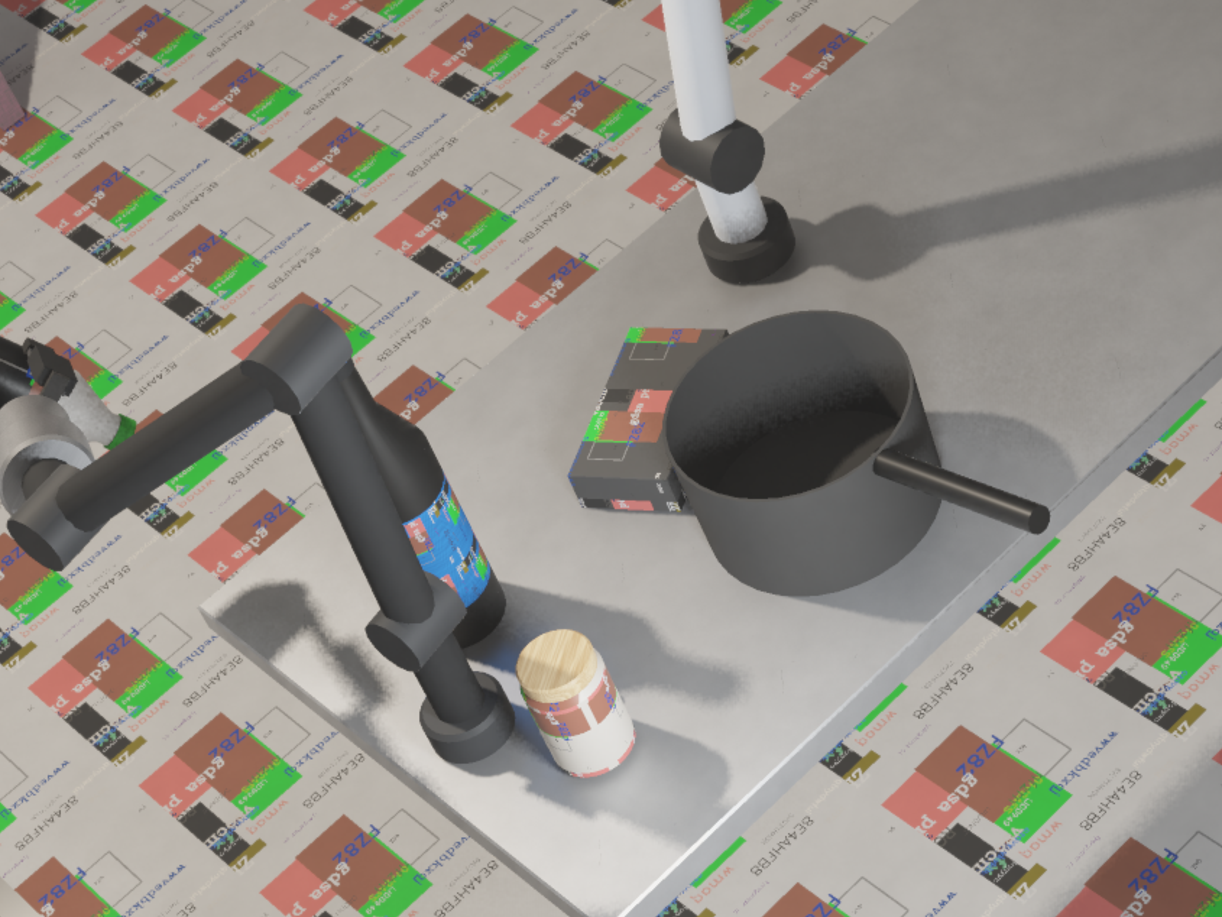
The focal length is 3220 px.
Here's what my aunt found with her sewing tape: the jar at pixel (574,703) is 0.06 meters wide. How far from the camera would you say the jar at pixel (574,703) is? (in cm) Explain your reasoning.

True span ≈ 6.0 cm, as given
Opposite edges: (535, 722), (613, 683)
Span in pixels = √((613 − 535)² + (722 − 683)²) = 87 px
Depth = focal length × true span / span in pixels = 3220 × 6.0 / 87 = 222.1 cm
